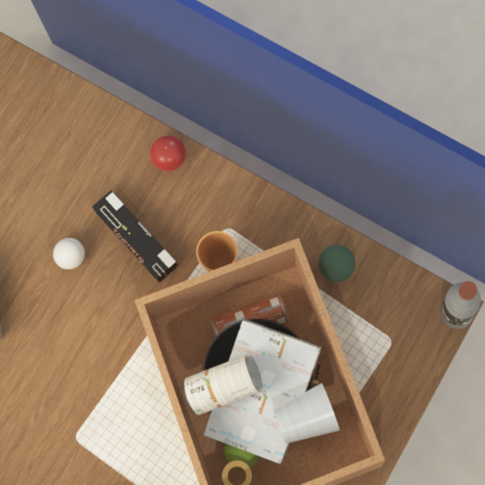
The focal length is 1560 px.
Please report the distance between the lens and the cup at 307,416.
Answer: ~2.6 meters
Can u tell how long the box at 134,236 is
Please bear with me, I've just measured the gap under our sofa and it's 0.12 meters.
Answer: ~0.19 meters
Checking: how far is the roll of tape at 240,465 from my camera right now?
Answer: ~2.67 meters
